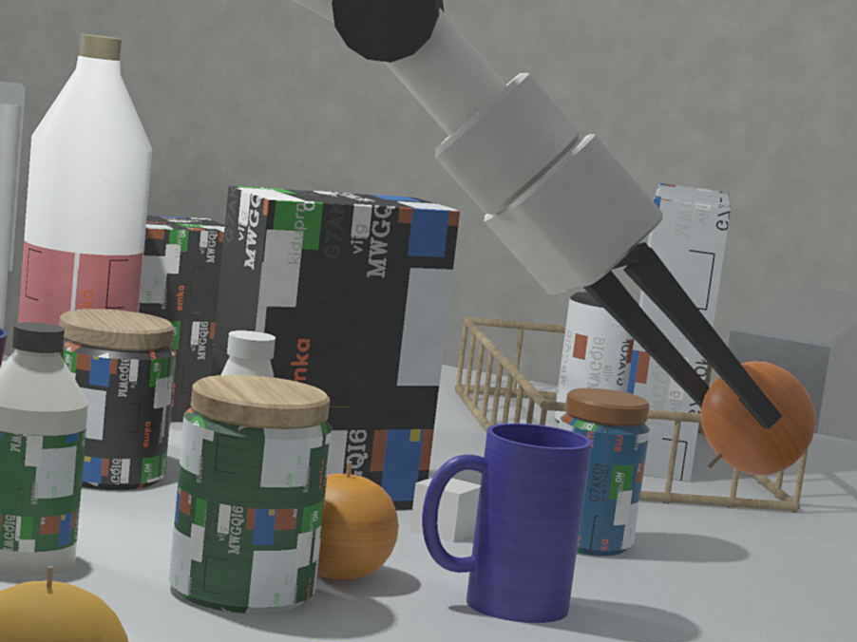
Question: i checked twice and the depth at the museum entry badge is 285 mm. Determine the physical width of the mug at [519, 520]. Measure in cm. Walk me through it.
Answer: Distance from the camera ≈ 121.8 cm
Edges: (423, 509), (578, 530)
Apparent span = √((578 − 423)² + (530 − 509)²) = 156 px
Focal length ≈ 1950 px
Physical span = distance from the camera × apparent span ÷ focal length = 121.8 × 156 ÷ 1950 = 9.7 cm
